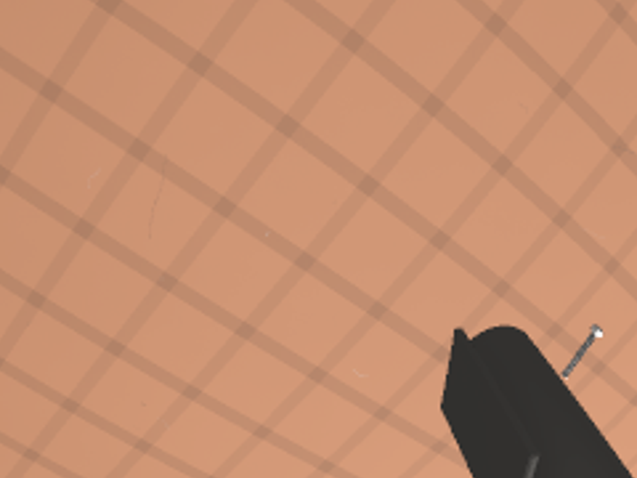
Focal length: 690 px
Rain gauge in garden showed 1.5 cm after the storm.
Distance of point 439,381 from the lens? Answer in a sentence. Point 439,381 sits about 24.3 cm away.
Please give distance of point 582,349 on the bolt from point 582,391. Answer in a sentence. It's about 2.4 cm.
